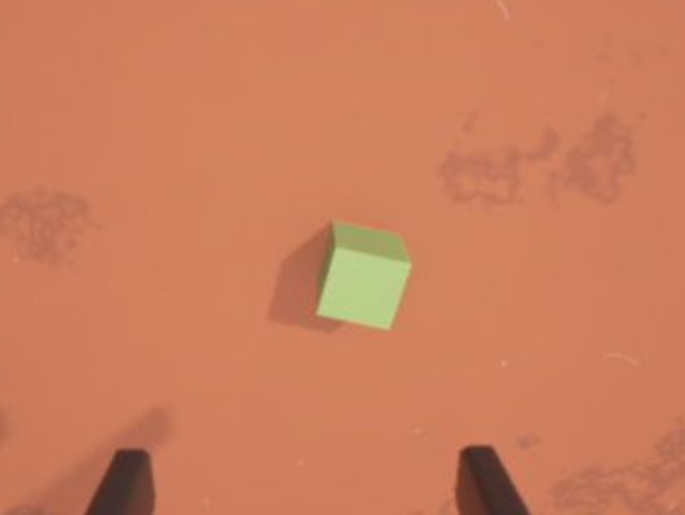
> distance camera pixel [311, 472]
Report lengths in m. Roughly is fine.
0.28 metres
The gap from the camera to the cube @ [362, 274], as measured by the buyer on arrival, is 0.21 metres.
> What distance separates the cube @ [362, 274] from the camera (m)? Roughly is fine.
0.21 metres
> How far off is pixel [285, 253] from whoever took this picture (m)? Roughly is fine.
0.23 metres
